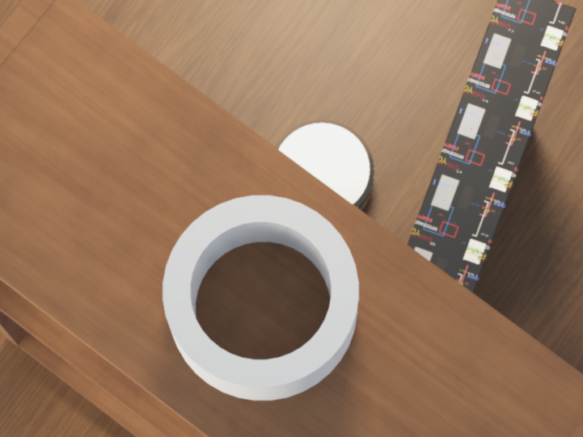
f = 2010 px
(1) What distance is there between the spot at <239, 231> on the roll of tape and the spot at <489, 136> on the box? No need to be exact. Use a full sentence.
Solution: The Euclidean distance from the spot at <239, 231> on the roll of tape to the spot at <489, 136> on the box measures 12 in.
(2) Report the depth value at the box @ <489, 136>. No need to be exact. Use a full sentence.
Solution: Seen from the camera, the box @ <489, 136> lies at a depth of 54 in.
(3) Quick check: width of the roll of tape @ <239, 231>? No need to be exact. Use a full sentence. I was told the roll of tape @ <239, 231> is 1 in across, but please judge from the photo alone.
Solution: The width across the roll of tape @ <239, 231> works out to 4 in.
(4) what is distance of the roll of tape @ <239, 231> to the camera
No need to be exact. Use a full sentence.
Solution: The camera sees the roll of tape @ <239, 231> at a depth of 43 in.
